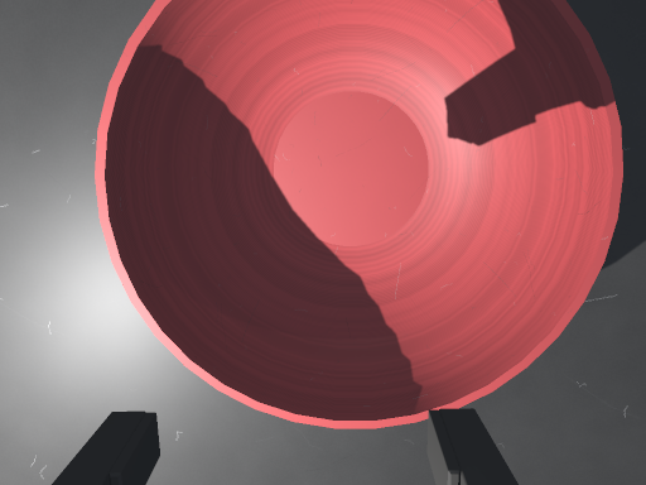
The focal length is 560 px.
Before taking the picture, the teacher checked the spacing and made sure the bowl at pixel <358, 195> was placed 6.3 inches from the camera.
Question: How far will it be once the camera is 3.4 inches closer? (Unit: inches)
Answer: It works out to 2.9 inches.

